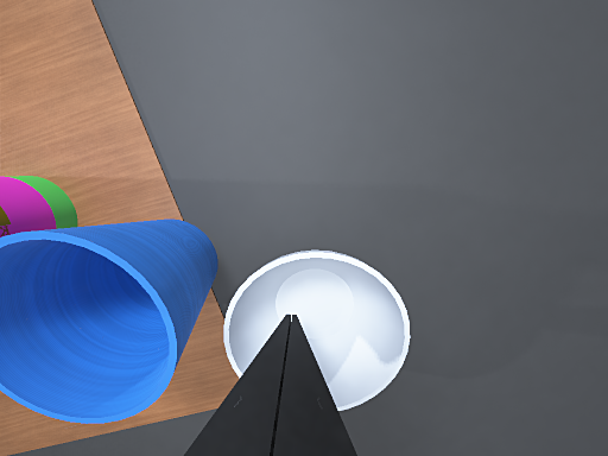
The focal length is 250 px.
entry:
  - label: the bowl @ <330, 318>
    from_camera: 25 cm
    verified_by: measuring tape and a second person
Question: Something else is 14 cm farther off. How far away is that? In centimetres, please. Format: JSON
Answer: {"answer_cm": 39}

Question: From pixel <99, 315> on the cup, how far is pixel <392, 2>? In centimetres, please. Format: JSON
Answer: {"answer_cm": 33.3}

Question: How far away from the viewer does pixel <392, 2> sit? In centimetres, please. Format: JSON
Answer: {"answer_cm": 19}

